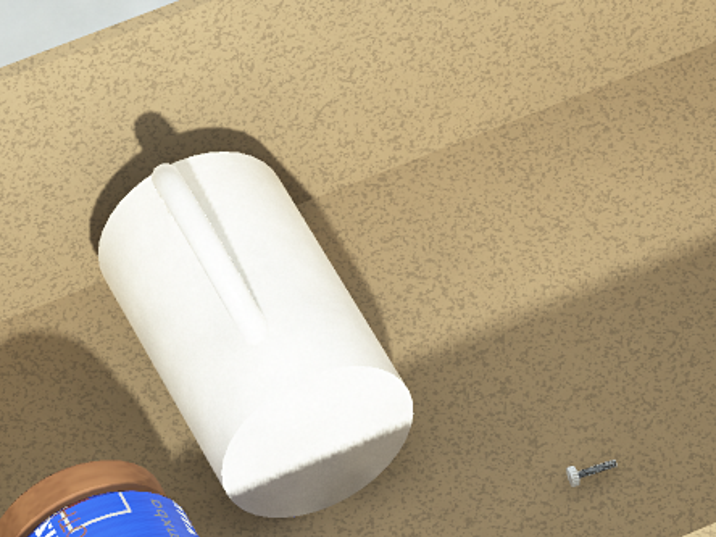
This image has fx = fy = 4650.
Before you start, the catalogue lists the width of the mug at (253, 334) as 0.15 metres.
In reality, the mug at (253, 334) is 0.15 metres wide.
